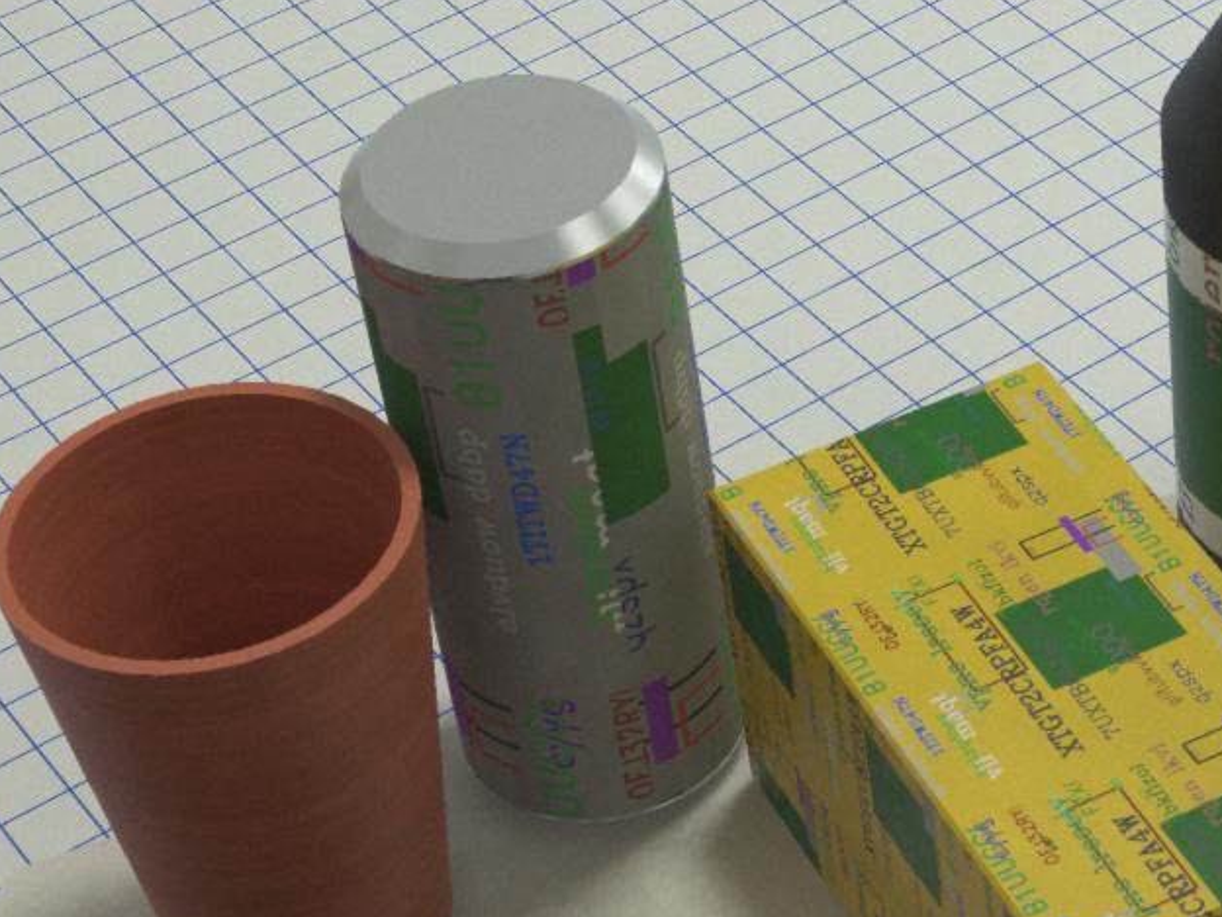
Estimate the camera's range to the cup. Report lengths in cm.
59.9
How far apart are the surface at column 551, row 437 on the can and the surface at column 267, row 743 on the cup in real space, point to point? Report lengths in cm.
6.7
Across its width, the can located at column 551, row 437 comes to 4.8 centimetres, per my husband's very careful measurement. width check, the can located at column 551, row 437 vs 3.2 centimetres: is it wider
yes
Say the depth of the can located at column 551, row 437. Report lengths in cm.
62.1
